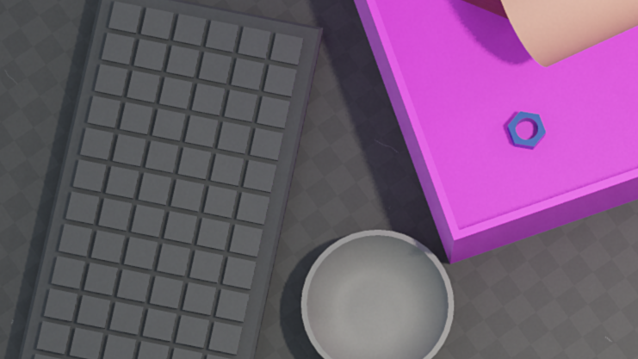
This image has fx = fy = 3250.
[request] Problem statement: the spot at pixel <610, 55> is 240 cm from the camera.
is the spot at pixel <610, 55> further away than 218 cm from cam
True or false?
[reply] True
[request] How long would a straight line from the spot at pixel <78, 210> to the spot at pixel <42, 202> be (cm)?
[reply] 4
